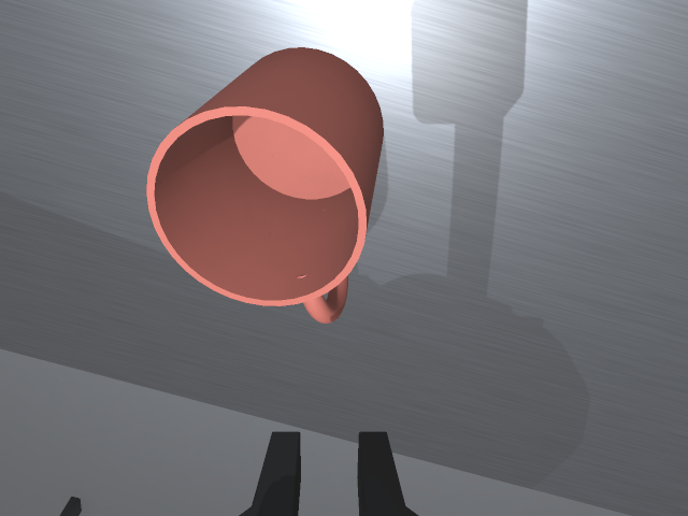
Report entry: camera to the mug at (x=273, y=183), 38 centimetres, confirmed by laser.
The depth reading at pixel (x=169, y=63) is 34.6 centimetres.
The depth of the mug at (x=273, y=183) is 38 centimetres.
